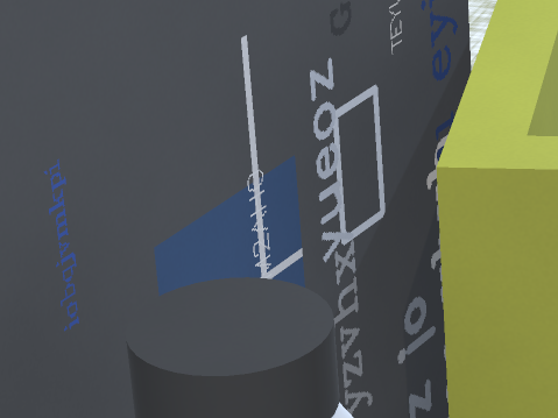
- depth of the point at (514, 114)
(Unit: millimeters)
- Close to 410 mm.
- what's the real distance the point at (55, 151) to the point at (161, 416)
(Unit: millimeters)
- It comes to 57 mm.
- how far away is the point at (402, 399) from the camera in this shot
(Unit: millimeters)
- Close to 490 mm.
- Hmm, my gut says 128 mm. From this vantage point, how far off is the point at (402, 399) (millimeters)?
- 490 mm.
